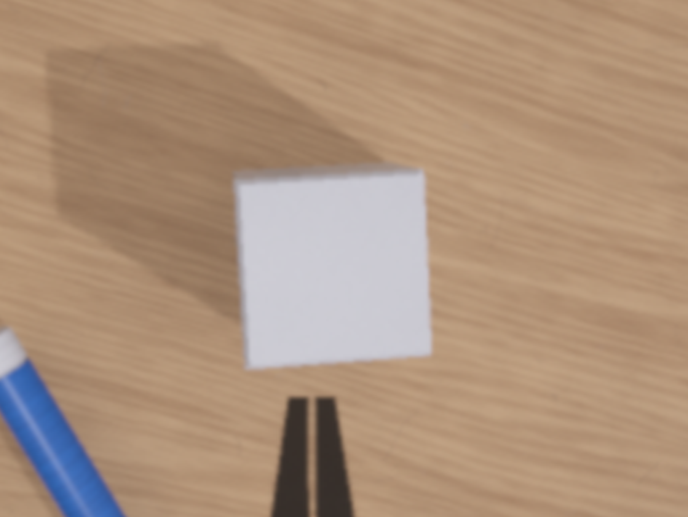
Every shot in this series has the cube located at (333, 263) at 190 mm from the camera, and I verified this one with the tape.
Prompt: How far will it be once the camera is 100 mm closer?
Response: 90 mm.

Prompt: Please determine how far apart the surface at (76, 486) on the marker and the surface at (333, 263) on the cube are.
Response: 91 mm.

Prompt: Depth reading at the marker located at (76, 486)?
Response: 220 mm.

